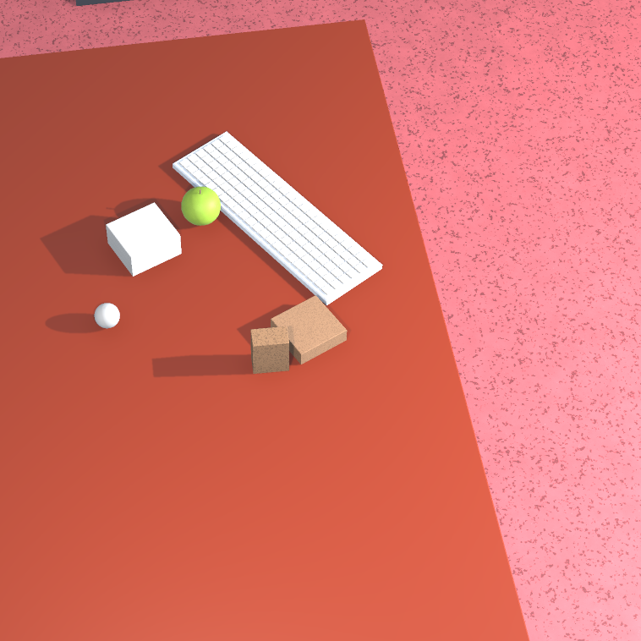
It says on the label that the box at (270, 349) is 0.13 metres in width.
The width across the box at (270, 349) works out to 0.13 metres.
